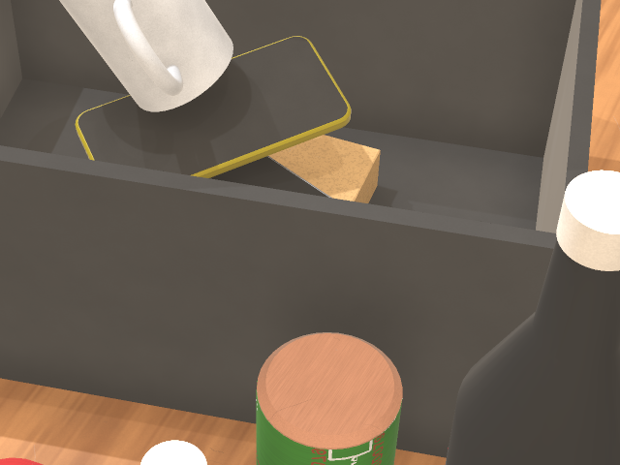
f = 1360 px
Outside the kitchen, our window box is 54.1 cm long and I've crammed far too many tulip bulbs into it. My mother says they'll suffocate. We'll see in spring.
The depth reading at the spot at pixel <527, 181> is 88.5 cm.
